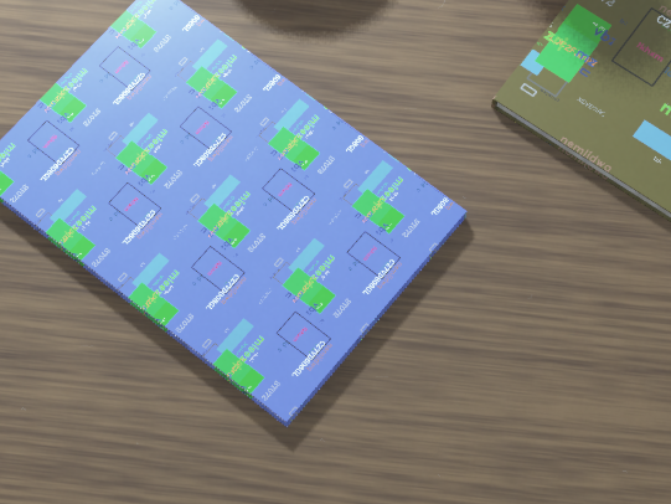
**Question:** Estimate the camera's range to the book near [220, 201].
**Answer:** around 117.7cm

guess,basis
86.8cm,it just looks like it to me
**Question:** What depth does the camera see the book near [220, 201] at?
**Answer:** around 117.7cm

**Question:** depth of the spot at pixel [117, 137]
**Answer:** around 119.1cm

